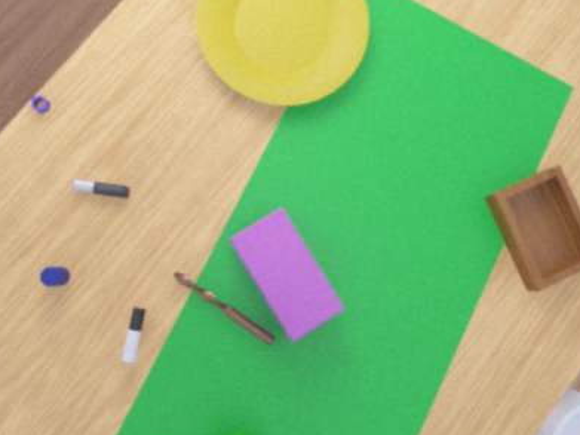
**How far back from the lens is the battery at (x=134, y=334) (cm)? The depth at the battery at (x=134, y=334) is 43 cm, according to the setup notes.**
The camera is 43 cm from the battery at (x=134, y=334).

